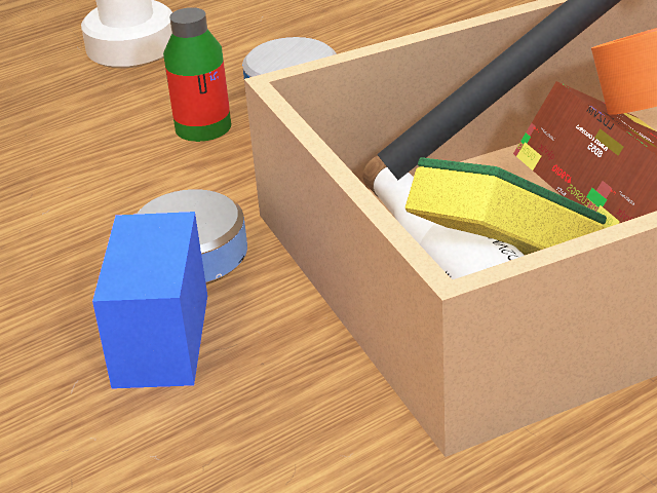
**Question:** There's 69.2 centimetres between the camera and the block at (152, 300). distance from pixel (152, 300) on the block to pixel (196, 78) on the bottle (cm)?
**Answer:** 27.1 centimetres.

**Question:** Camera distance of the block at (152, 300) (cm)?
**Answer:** 69.2 centimetres.

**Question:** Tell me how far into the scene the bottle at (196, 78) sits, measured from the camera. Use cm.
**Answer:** 91.9 centimetres.

